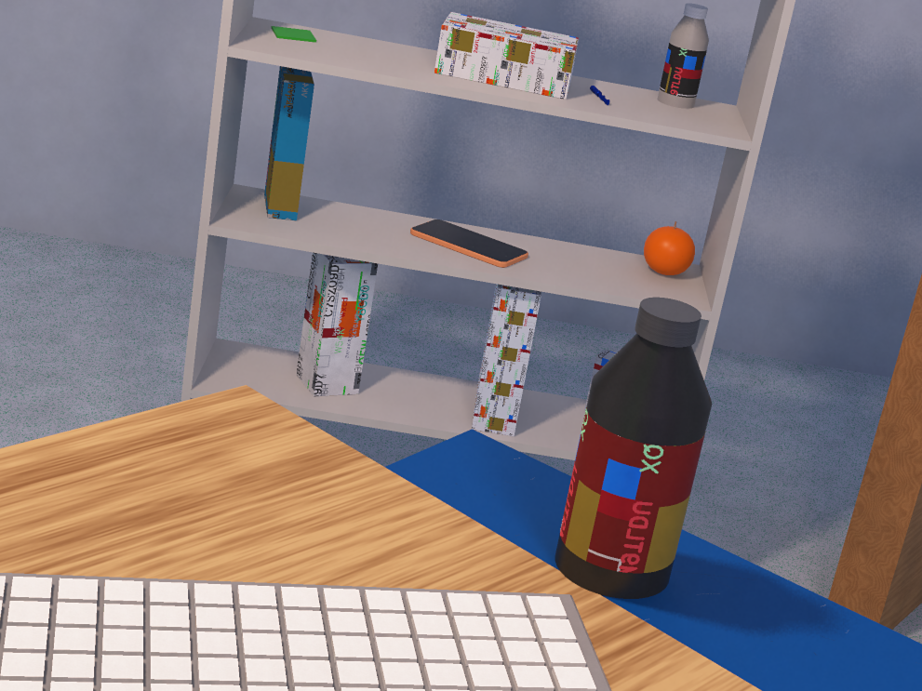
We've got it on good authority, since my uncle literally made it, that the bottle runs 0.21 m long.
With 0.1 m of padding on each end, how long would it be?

0.41 m

